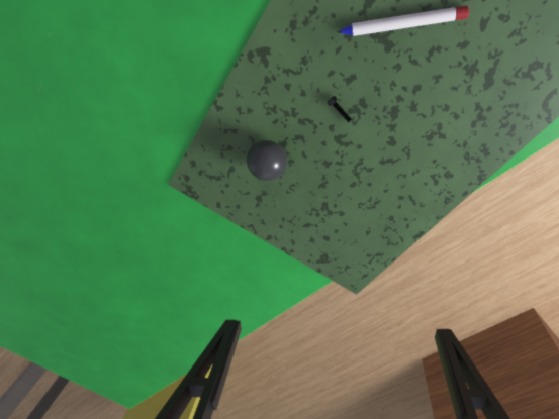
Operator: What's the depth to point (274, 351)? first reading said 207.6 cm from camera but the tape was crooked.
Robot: about 188.1 cm
